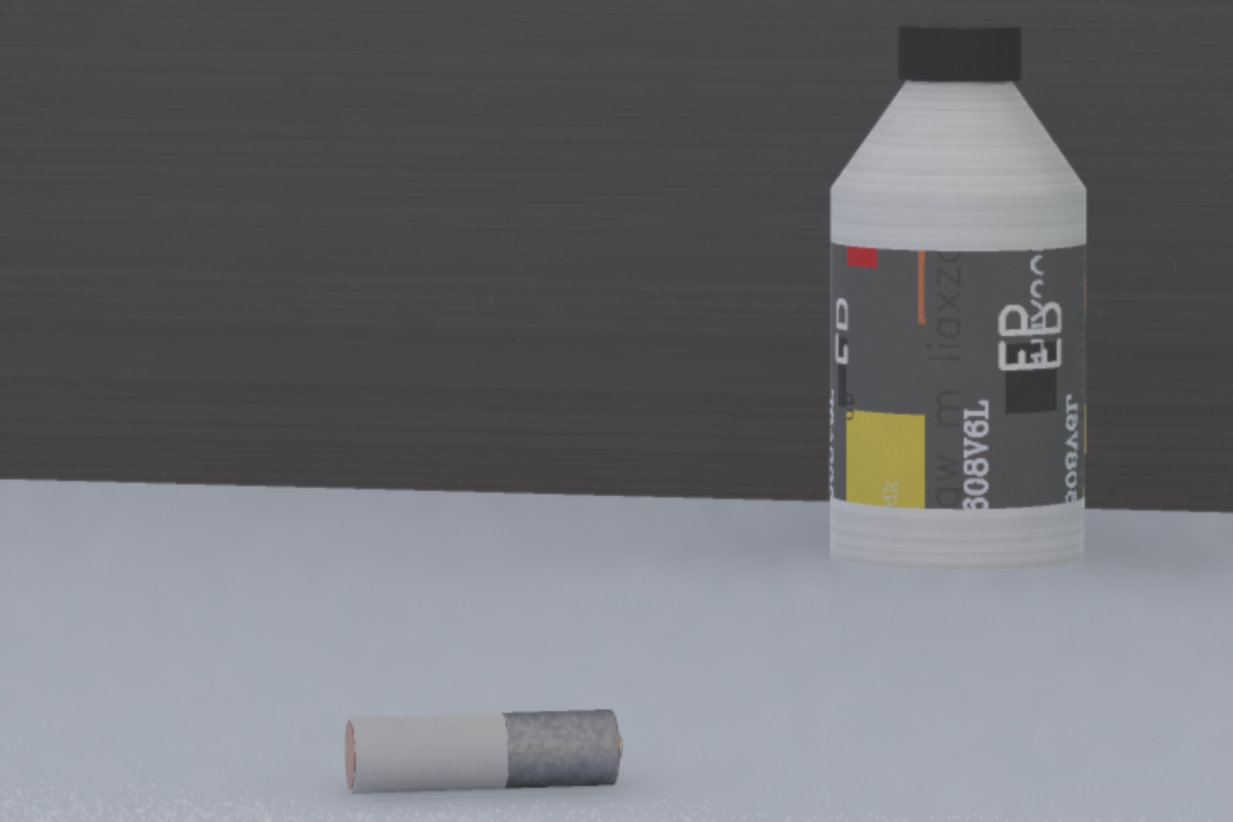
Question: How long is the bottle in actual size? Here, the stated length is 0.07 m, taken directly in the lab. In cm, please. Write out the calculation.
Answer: Real span ~ 7.0 cm (your figure)
There's nothing to calculate: the length is 7.0 cm.
